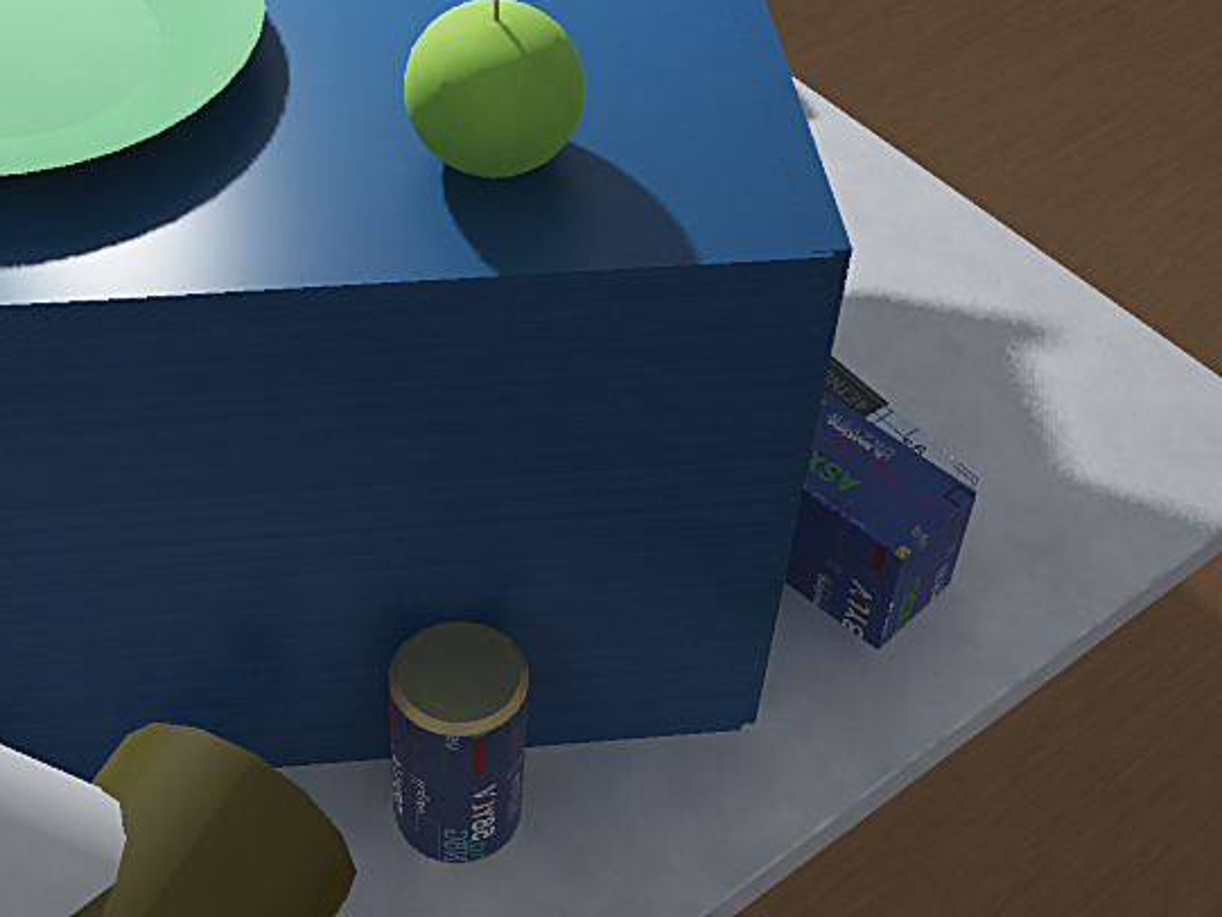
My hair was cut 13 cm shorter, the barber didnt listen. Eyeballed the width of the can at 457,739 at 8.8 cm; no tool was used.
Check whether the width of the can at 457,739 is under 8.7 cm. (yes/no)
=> Yes
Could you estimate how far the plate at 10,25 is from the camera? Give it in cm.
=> 88.1 cm
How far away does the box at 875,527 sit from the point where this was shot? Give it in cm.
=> 102.8 cm
